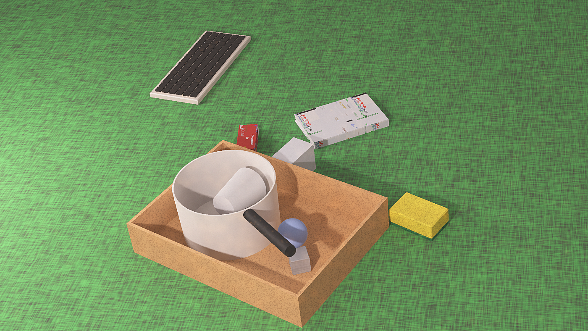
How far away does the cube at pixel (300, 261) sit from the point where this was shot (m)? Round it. 1.8
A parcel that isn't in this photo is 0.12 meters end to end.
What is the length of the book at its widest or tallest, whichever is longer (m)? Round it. 0.2
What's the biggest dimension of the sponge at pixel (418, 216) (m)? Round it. 0.1
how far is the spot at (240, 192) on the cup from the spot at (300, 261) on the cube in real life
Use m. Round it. 0.2
